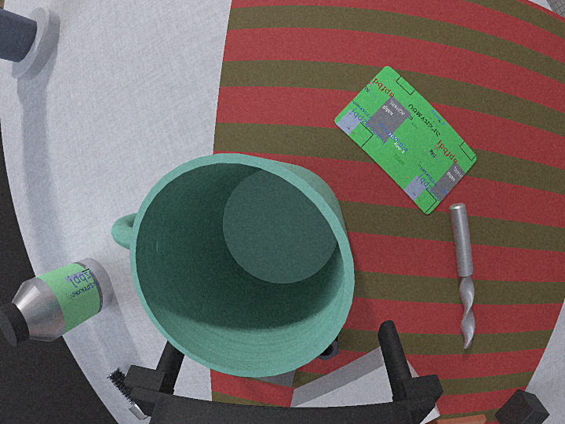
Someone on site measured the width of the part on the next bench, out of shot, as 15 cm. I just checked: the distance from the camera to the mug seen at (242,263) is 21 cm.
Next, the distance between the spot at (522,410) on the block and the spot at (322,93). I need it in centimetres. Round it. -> 35 cm
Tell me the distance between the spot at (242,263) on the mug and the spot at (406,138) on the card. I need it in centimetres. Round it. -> 15 cm
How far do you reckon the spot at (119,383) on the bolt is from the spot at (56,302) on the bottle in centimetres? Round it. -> 13 cm
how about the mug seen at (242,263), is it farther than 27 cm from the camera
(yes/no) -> no
